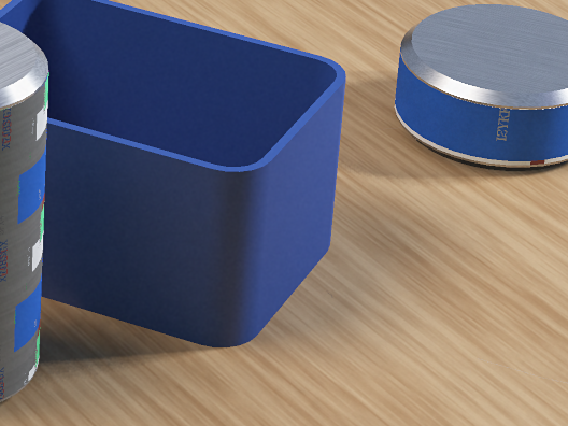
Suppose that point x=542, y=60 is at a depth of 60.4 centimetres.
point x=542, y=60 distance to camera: 60.4 centimetres
